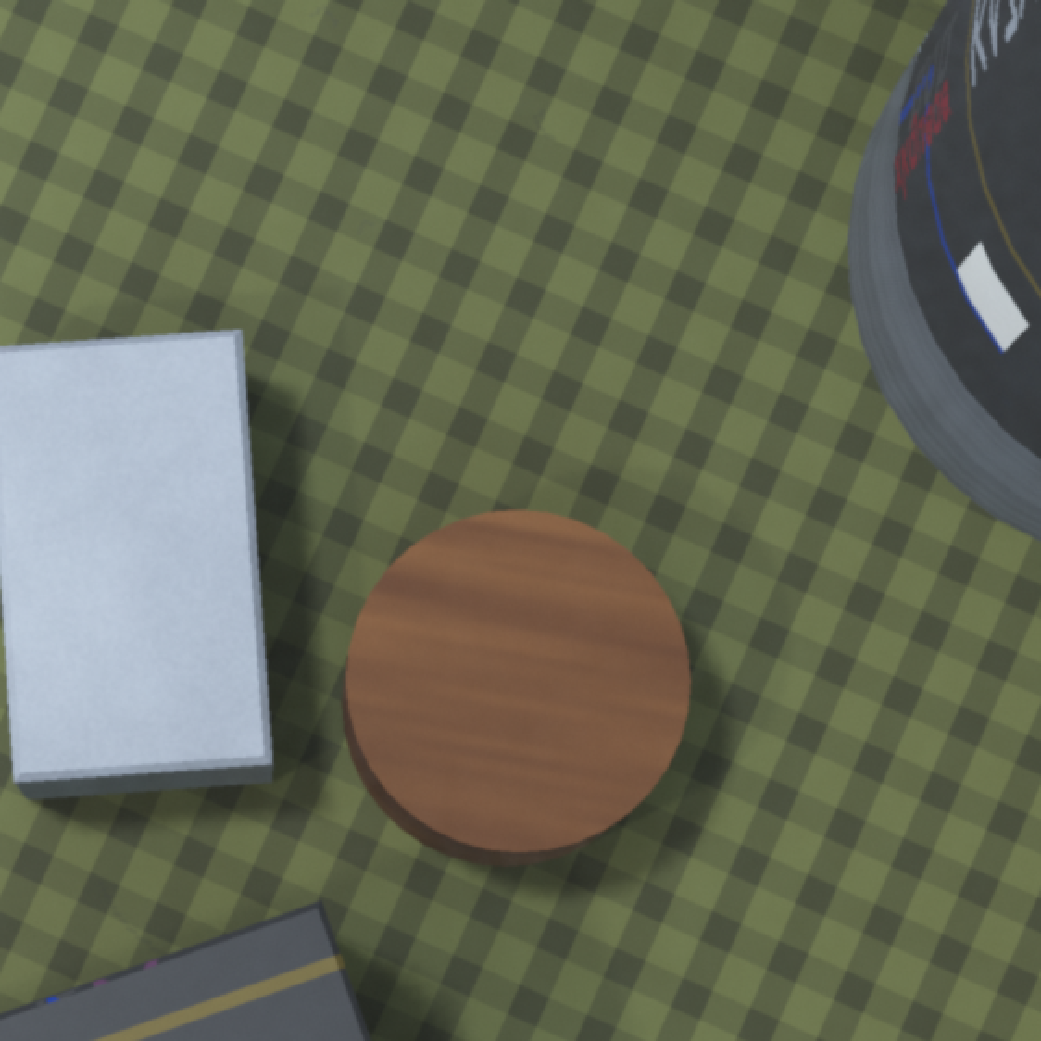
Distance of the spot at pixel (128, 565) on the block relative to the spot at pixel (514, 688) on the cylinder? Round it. roughly 5 cm
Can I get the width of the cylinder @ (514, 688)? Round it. roughly 5 cm
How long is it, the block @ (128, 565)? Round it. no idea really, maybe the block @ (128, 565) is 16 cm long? roughly 6 cm
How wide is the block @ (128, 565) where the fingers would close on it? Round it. roughly 3 cm
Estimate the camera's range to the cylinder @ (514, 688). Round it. roughly 49 cm
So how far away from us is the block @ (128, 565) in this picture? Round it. roughly 50 cm
